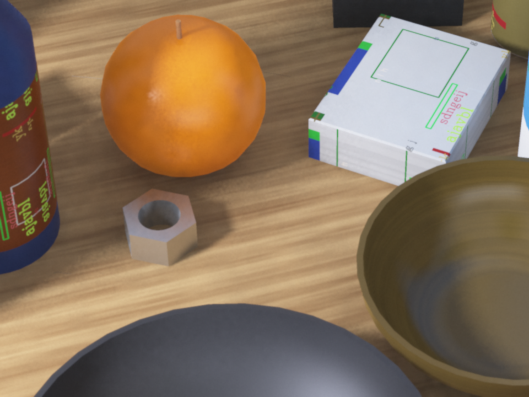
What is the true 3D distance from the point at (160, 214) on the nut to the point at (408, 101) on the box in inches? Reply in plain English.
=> Somewhere around 5.4 in.
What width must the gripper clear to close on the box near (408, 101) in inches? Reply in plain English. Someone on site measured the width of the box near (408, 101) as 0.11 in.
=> Roughly 3.2 in. The 0.11 in figure must have the wrong number or unit.
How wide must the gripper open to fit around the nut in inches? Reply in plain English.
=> Roughly 1.3 in.
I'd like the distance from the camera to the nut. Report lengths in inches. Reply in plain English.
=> The camera is 33.4 in from the nut.
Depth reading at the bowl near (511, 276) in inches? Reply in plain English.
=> About 32.6 in.
